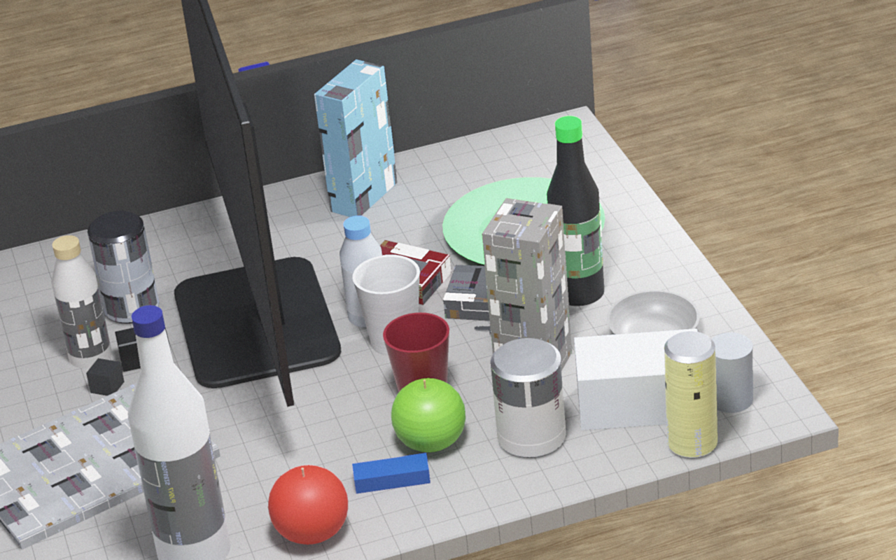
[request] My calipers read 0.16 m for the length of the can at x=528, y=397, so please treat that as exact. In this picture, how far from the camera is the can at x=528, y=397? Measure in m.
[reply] roughly 2.95 m
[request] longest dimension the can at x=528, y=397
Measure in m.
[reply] 0.16 m
